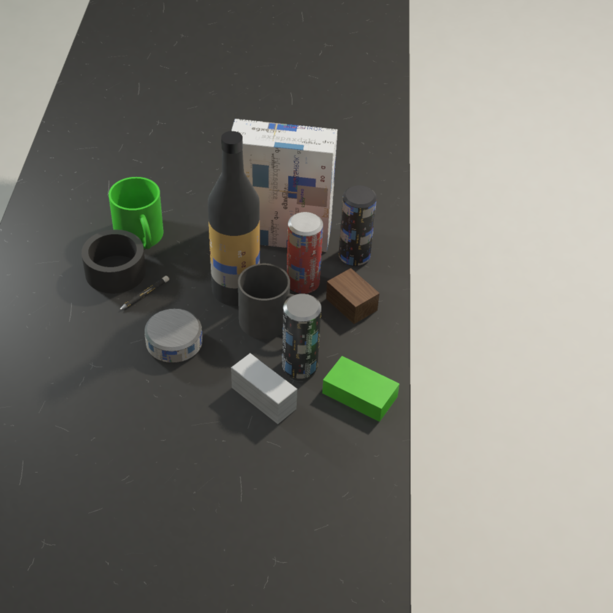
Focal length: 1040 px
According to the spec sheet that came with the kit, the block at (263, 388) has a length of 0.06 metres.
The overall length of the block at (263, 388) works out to 0.06 metres.
